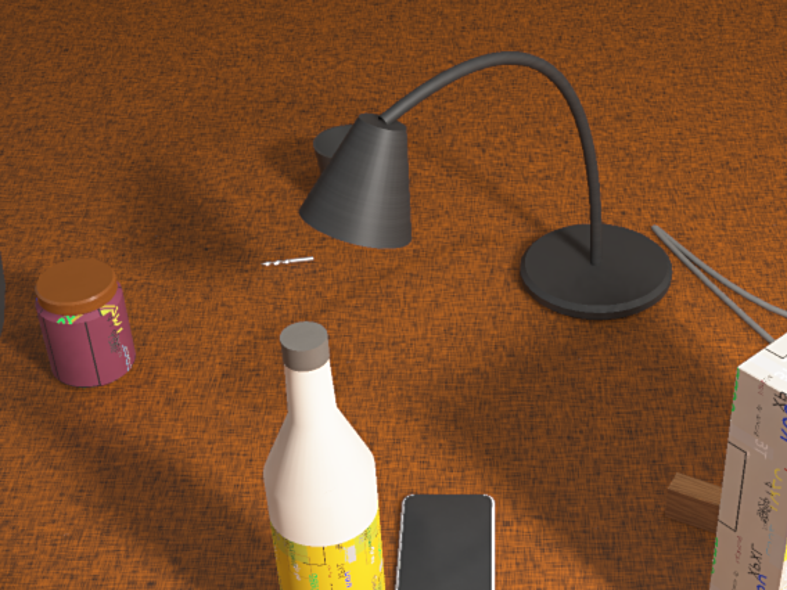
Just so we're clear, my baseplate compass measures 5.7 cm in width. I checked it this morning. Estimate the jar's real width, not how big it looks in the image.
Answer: Approximately 7.6 cm.
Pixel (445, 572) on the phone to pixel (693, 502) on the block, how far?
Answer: Approximately 20.9 cm.
